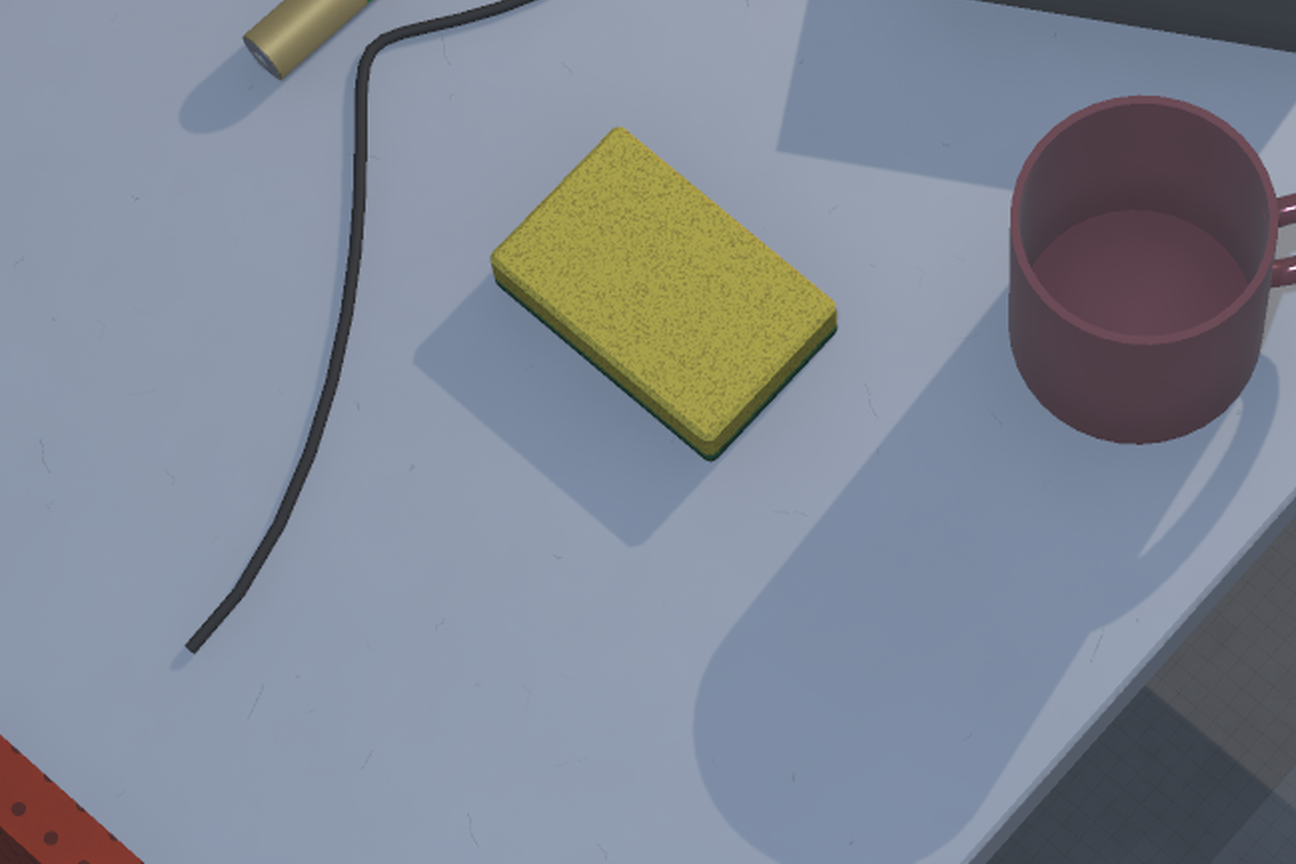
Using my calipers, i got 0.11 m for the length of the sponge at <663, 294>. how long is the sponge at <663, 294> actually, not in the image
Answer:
0.11 m
